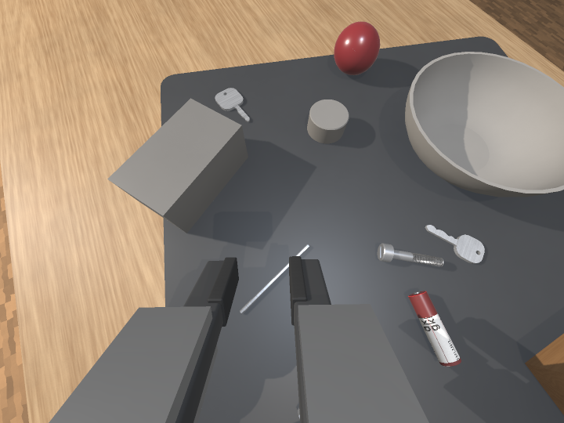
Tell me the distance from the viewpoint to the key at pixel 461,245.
20.4 cm
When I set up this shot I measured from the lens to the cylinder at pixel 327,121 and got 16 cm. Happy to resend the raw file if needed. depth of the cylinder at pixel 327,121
16 cm
